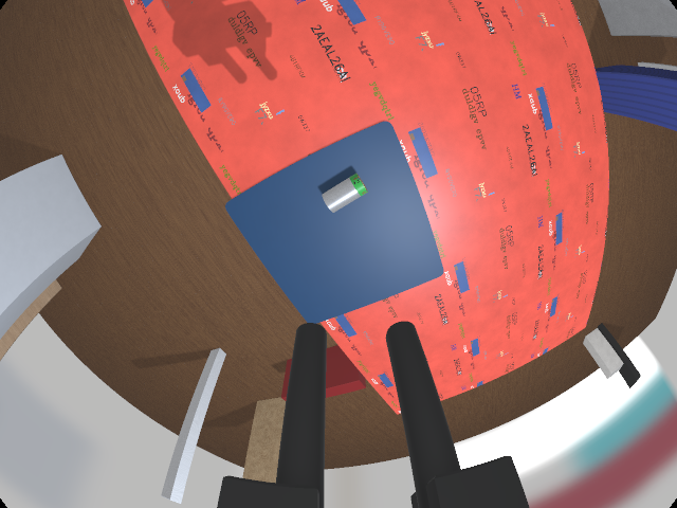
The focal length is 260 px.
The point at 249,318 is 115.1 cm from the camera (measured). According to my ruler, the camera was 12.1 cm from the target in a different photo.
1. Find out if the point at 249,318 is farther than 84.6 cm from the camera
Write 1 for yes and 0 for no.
1
